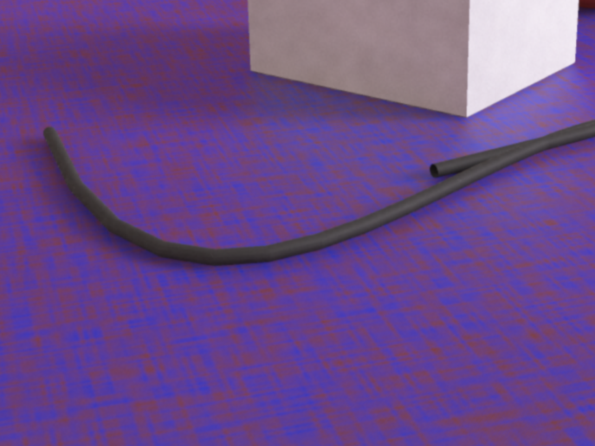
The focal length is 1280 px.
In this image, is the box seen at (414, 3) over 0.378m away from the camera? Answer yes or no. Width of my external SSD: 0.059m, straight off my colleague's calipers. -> yes
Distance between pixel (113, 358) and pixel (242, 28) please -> 0.293m
